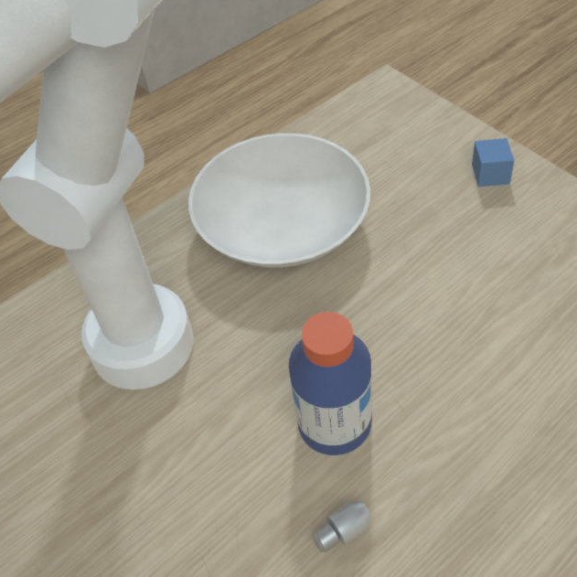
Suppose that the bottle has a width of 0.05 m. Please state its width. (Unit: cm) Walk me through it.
True size = 5.0 cm (as stated)
There's nothing to calculate: the width is 5.0 cm.
